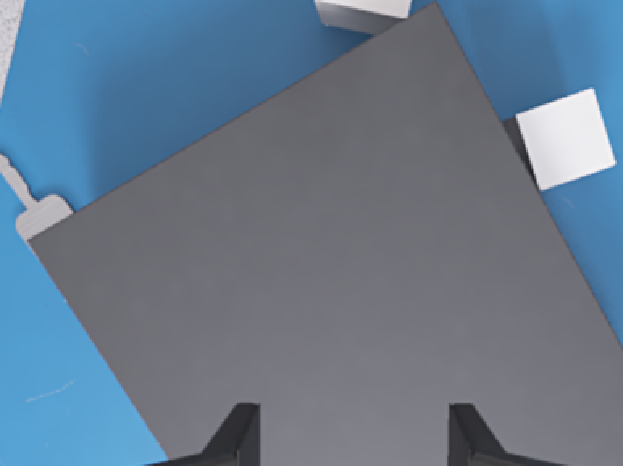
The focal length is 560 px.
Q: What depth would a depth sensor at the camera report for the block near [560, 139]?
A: 23.1 centimeters
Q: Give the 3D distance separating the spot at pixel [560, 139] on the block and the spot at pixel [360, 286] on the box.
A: 10.6 centimeters
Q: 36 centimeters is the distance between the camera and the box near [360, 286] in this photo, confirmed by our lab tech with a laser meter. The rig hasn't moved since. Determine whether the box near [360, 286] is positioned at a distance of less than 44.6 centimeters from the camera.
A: yep
